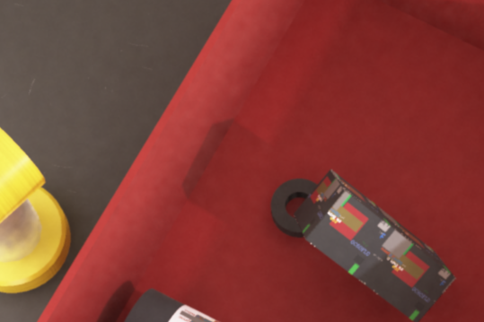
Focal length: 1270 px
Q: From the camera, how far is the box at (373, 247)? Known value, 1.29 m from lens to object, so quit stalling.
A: 1.29 m
